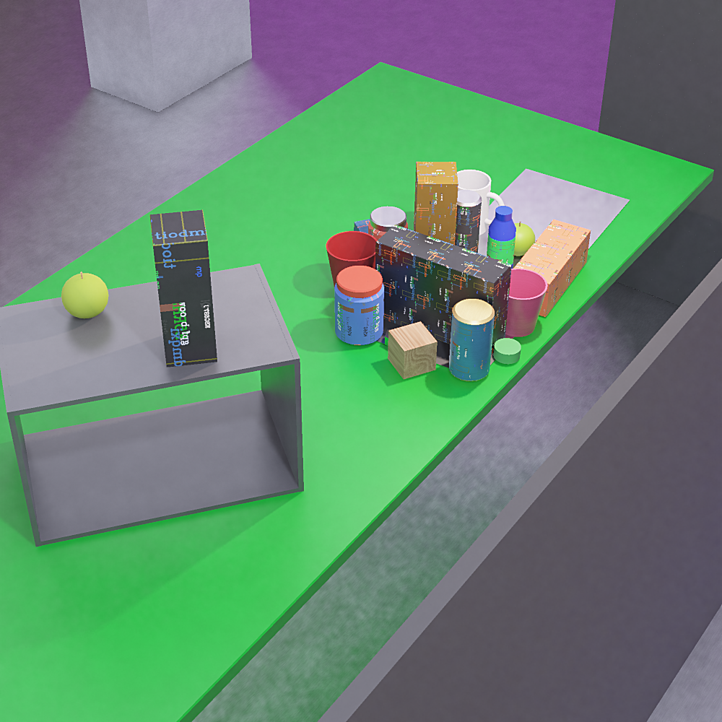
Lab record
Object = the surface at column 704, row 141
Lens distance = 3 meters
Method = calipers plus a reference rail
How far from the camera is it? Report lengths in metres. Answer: 3 meters.
